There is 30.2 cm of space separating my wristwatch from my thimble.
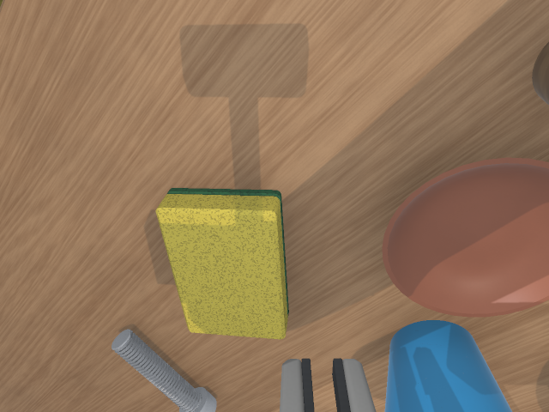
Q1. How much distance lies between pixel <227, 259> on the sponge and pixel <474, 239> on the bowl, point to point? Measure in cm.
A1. 14.8 cm

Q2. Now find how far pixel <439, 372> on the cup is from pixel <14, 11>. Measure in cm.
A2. 31 cm

